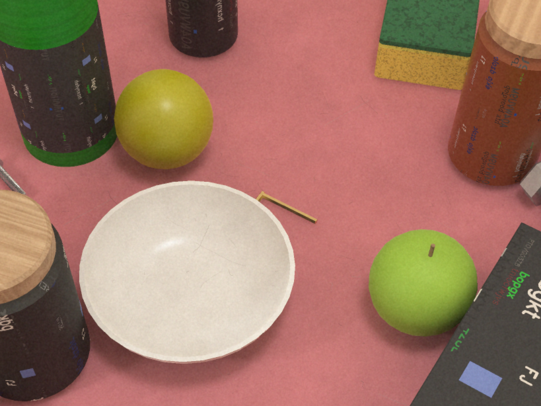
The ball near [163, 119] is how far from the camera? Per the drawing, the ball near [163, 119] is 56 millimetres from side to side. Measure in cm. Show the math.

Physical span = 5.6 cm (from the question)
Edge pixels: (114, 119), (213, 119)
Span in the image = 213 - 114 = 99 px
Focal length ≈ 950 px
Distance from the camera = focal length · physical span / span in the image = 950 · 5.6 / 99 = 53.7 cm
